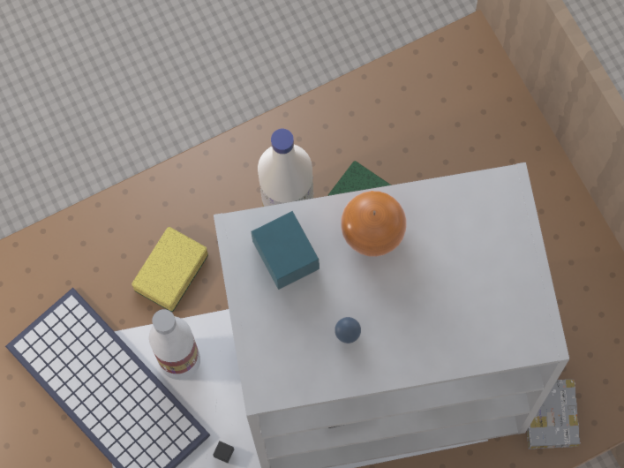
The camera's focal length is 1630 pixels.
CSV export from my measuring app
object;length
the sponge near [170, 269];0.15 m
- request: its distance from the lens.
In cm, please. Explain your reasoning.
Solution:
Real span = 15.0 cm (as stated)
Edge pixels: (151, 299), (189, 238)
Span in the image = √((189 − 151)² + (299 − 238)²) = 72 px
Depth = focal length × real span / span in the image = 1630 × 15.0 / 72 = 339.6 cm
